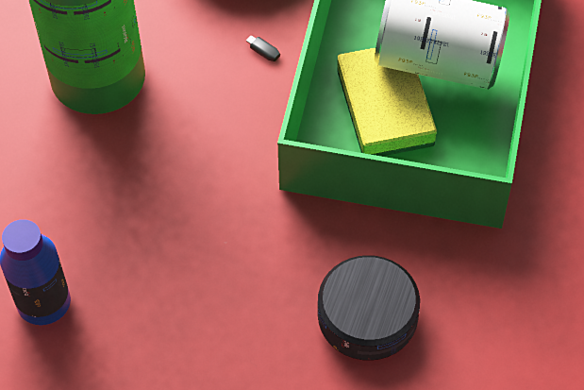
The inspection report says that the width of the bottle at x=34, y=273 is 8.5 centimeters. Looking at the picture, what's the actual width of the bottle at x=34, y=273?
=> 8.5 centimeters
